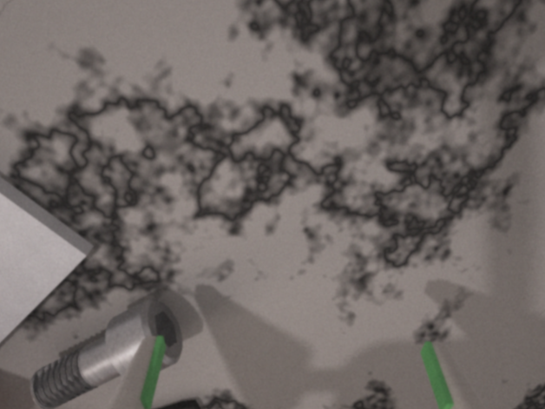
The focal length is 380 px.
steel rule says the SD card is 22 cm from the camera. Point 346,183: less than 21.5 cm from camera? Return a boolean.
True

